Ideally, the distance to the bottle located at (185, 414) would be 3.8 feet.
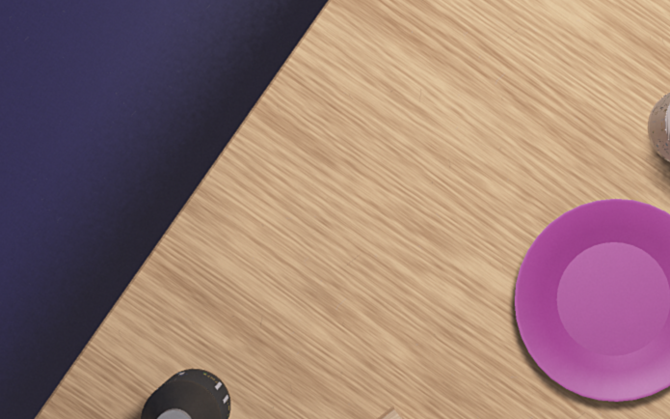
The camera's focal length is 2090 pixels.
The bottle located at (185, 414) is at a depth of 5.5 feet.
